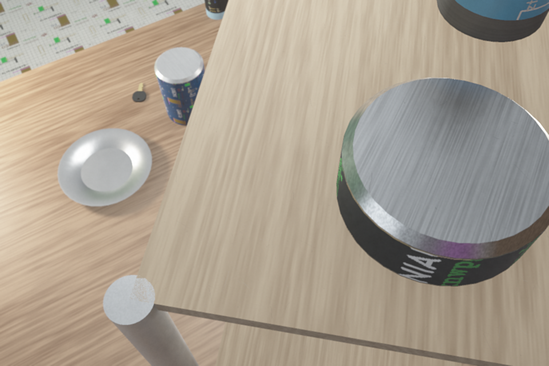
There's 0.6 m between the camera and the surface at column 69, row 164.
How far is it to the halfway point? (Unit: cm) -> 30 centimeters.
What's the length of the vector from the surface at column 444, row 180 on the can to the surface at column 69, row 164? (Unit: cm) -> Around 53.2 centimeters.
